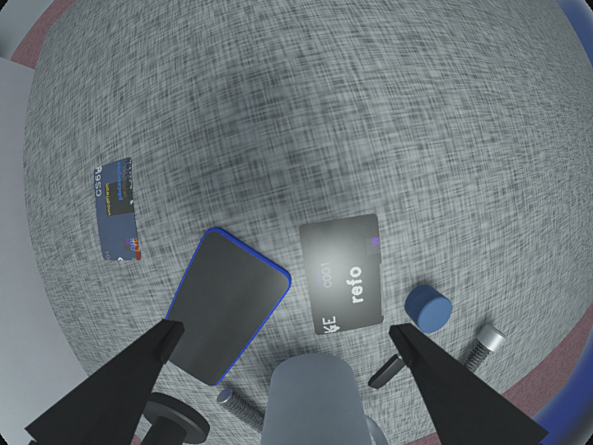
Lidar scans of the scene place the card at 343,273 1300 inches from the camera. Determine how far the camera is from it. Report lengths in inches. Roughly 5.9 inches. The 1300 inches figure must have the wrong number or unit.
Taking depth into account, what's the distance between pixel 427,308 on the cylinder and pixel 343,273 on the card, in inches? ~2.5 inches
